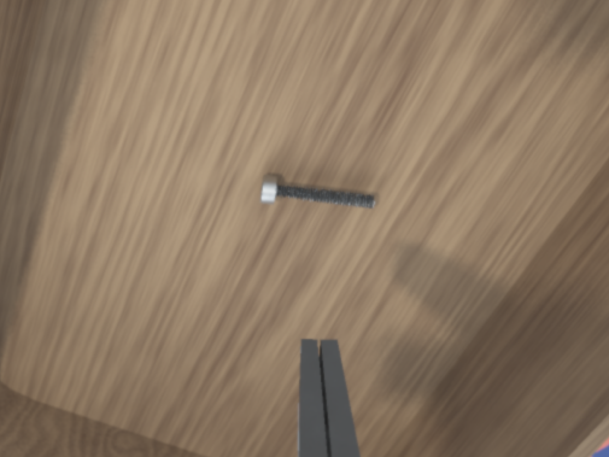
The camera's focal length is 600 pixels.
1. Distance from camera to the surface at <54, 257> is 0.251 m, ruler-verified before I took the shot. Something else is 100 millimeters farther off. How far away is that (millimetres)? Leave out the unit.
351
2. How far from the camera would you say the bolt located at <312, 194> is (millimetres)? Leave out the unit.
232
